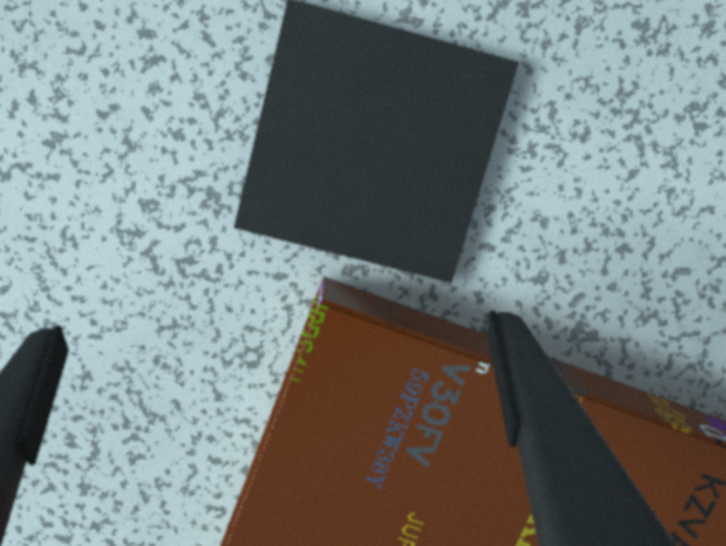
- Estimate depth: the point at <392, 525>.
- 17.6 centimeters
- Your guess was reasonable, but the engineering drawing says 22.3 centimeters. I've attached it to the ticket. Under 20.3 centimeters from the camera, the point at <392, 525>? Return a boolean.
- false
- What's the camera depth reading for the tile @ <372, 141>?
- 21.4 centimeters
